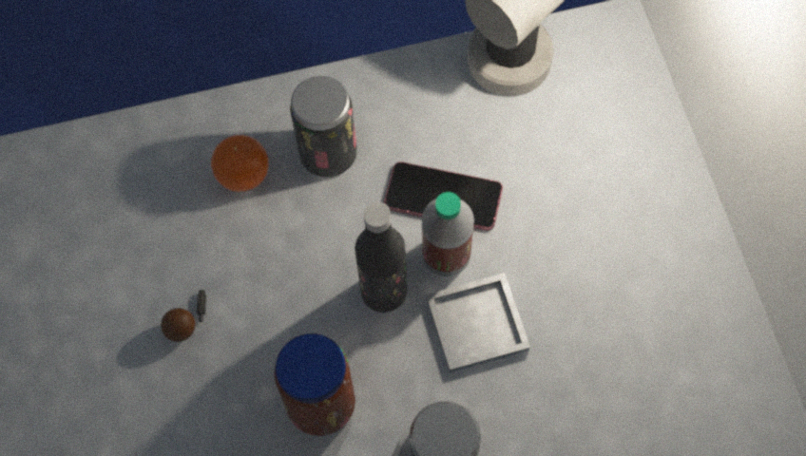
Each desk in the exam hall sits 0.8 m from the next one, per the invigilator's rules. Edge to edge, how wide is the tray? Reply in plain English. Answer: The width of the tray is 0.1 m.
